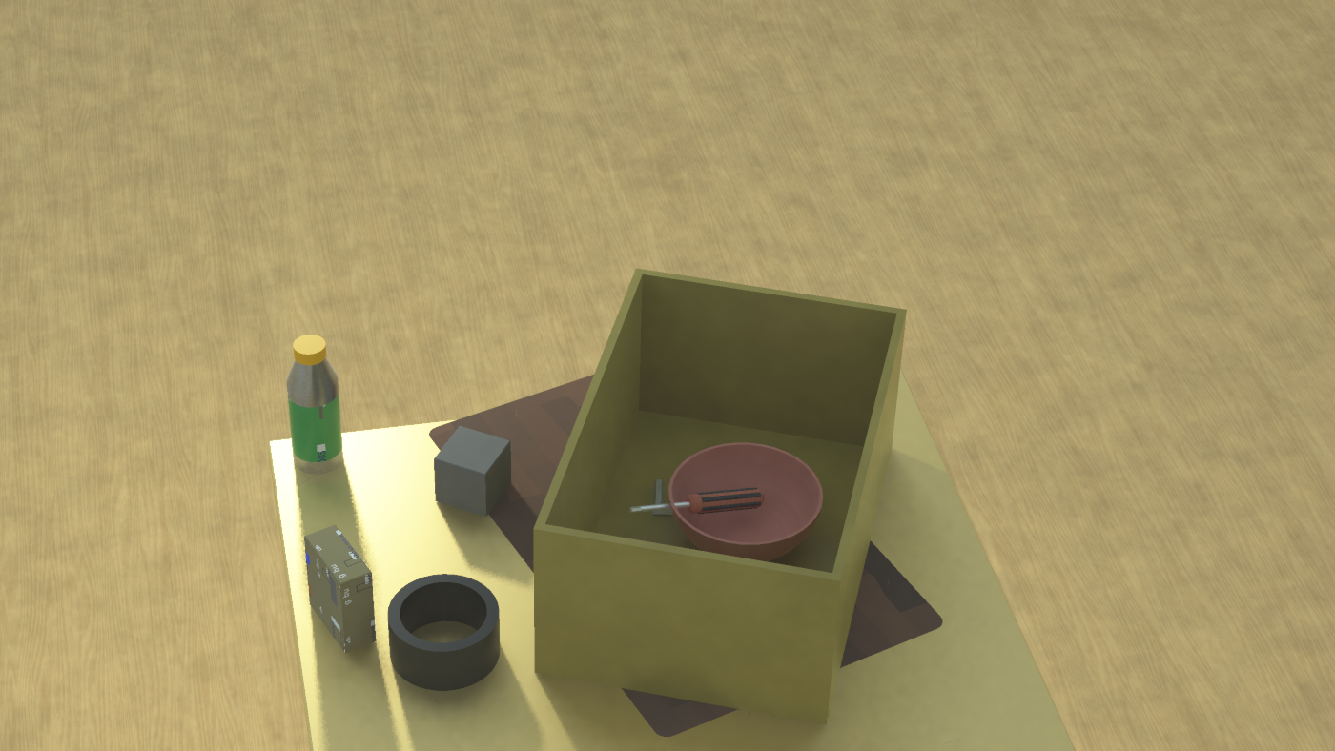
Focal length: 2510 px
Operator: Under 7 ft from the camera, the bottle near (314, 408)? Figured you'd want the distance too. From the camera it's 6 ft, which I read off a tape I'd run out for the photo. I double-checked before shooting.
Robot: Yep.
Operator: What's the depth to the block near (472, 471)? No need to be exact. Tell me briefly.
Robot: The camera is 6 ft from the block near (472, 471).
